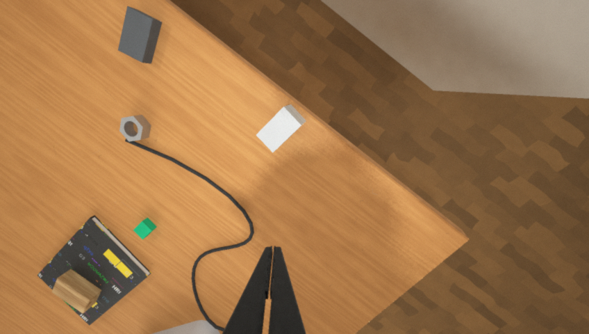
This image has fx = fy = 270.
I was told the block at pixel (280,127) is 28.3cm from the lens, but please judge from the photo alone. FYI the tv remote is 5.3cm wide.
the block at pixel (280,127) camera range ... 30.5cm
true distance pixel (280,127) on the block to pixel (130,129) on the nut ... 22.4cm
